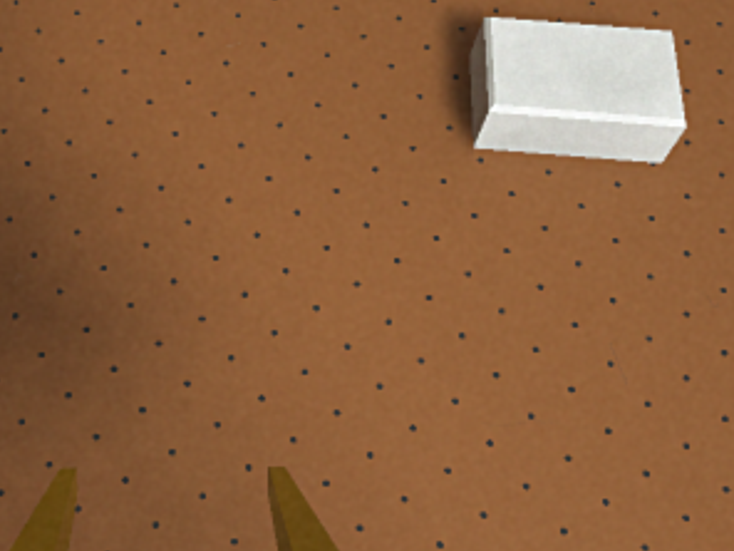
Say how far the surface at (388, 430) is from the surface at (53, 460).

79 mm

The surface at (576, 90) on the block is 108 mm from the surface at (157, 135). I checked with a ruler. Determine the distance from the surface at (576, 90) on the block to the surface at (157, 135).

108 mm

